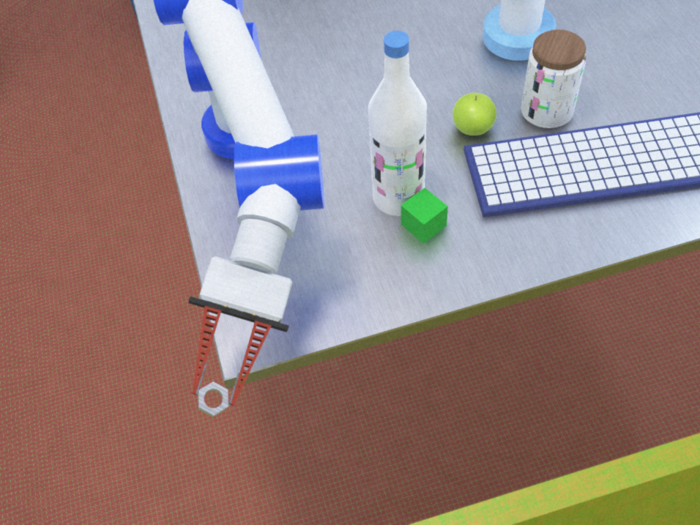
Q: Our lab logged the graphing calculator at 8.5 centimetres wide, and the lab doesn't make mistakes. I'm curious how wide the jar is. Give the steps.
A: Depth ≈ 120.0 cm
Edges: (526, 74), (580, 83)
Apparent size = √((580 − 526)² + (83 − 74)²) = 55 px
Focal length ≈ 820 px
True size = depth × apparent size ÷ focal length = 120.0 × 55 ÷ 820 = 8.0 cm
